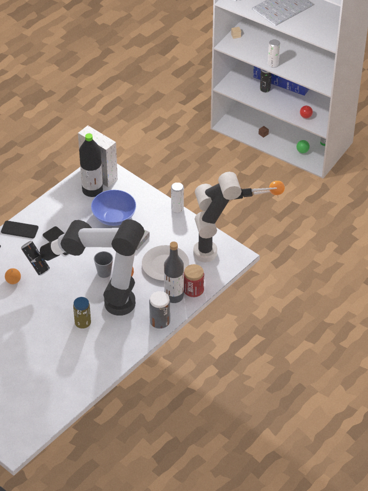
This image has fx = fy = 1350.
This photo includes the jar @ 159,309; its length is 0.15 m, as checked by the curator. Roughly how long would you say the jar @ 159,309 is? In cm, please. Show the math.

True span = 15.0 cm (your figure)
There's nothing to calculate: the length is 15.0 cm.
